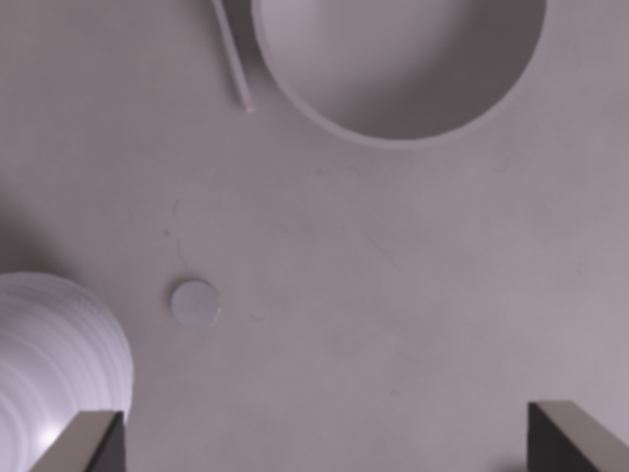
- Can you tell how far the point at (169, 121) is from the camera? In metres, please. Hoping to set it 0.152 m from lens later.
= 0.2
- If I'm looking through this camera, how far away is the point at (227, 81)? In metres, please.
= 0.198
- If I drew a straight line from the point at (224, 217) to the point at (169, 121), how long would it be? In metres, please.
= 0.04
